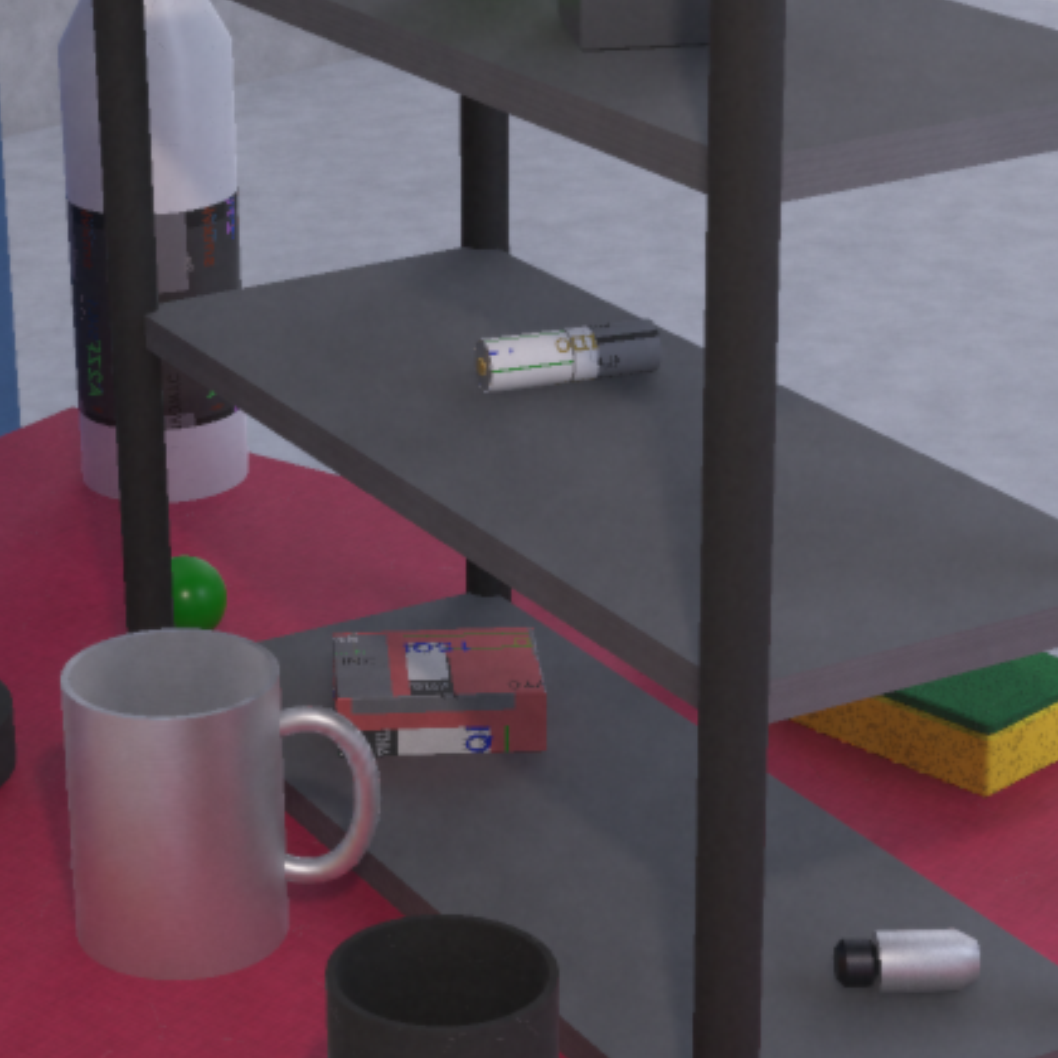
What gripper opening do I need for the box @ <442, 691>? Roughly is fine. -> About 0.09 m across.
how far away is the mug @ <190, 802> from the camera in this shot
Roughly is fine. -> Somewhere near 1.17 m.
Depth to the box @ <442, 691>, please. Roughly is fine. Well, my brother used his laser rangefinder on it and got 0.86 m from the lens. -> Based on your figure, 0.86 m.
